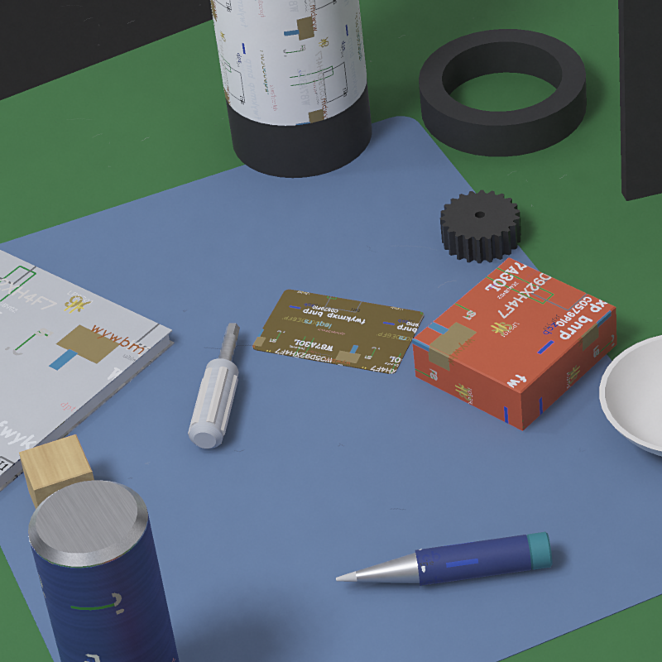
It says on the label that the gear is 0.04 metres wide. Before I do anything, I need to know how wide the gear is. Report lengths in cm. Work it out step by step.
Real size ≈ 4.0 cm (given)
So the width is 4.0 cm.
